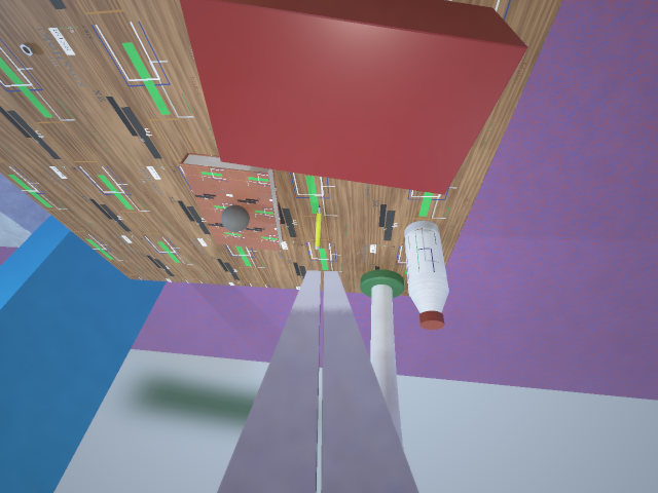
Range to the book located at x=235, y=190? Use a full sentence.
The camera is separated from the book located at x=235, y=190 by 393 millimetres.

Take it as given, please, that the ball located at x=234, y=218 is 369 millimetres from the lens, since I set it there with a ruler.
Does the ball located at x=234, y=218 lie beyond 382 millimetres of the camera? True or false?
false

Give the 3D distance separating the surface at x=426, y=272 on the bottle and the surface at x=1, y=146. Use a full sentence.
The surface at x=426, y=272 on the bottle and the surface at x=1, y=146 are 600 millimetres apart.

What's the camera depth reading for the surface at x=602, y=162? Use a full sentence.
The range from the camera to the surface at x=602, y=162 is 1136 millimetres.

